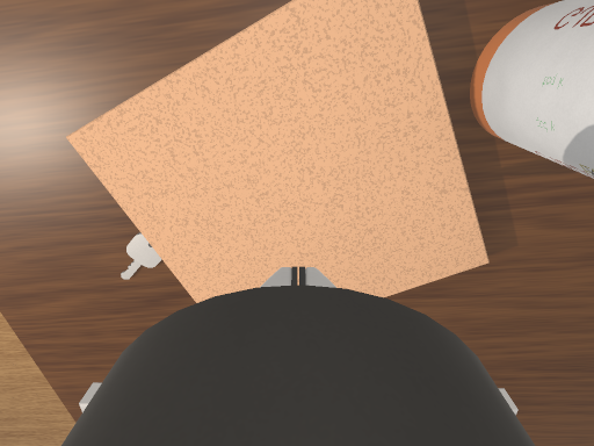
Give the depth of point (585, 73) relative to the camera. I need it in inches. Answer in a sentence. The camera is separated from point (585, 73) by 4.1 inches.
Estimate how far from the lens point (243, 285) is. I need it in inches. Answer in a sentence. Along the camera's viewing axis, point (243, 285) is 8.9 inches out.
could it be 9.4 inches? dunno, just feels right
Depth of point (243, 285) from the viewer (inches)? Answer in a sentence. The depth of point (243, 285) is 8.9 inches.
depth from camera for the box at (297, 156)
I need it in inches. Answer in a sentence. The z-distance from the camera to the box at (297, 156) is 7.1 inches.
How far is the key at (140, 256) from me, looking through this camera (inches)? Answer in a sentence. The depth of the key at (140, 256) is 9.4 inches.
